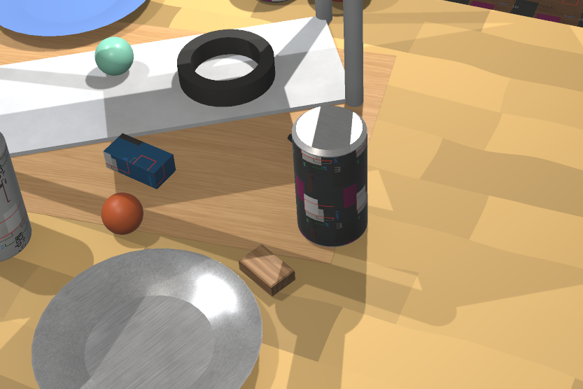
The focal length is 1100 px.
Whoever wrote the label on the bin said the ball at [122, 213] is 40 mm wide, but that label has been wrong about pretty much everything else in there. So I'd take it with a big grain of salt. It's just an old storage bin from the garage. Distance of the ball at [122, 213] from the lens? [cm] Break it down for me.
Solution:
Actual size ≈ 3.9 cm
Opposite edges: (101, 213), (143, 213)
Apparent size = 143 − 101 = 42 px
Distance from the camera = focal length × actual size ÷ apparent size = 1100 × 3.9 ÷ 42 = 102.1 cm
